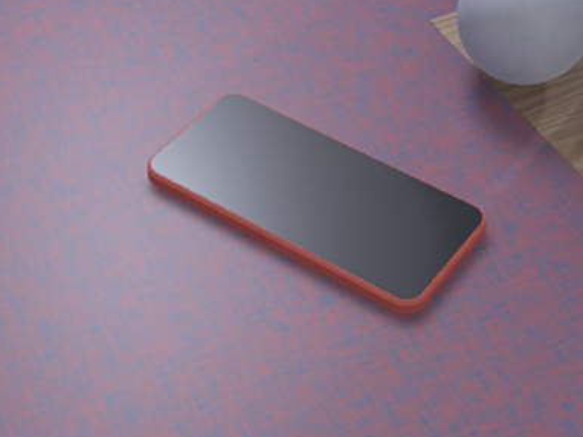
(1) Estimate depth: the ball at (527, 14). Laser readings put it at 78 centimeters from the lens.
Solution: 78 centimeters
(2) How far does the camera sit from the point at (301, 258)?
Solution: 73 centimeters
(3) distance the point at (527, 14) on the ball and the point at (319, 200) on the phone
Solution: 16 centimeters
